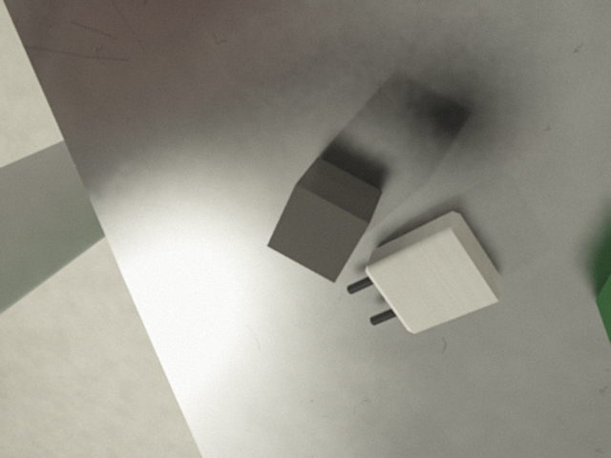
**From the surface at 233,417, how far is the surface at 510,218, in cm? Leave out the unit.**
20.1

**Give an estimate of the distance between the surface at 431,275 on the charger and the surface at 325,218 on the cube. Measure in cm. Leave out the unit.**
5.1

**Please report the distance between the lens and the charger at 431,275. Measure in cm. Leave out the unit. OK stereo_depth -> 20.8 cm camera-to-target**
20.8

